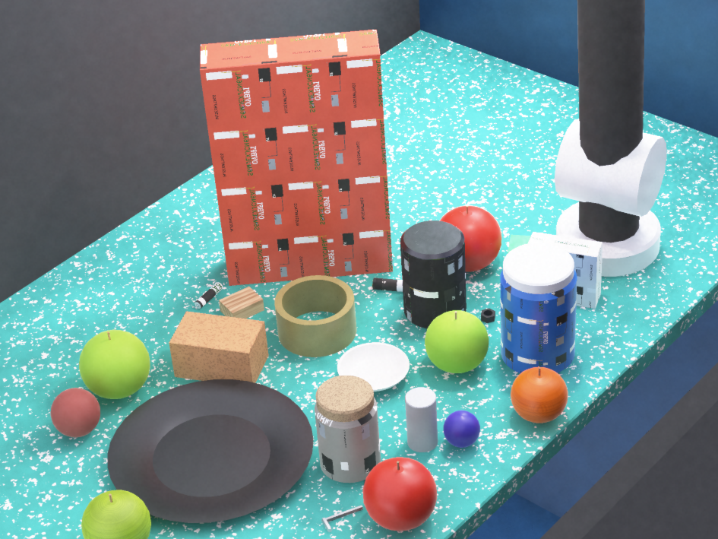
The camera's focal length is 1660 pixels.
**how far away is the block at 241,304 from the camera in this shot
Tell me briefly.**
About 1.98 metres from the camera.

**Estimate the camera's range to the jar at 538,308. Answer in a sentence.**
I'd say 1.8 metres.

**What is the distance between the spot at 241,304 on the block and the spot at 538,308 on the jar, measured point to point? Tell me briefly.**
Around 0.38 metres, point to point.

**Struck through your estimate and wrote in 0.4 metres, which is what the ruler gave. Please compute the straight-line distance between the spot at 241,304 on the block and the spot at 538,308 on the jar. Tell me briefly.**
Straight line: 0.4 metres.

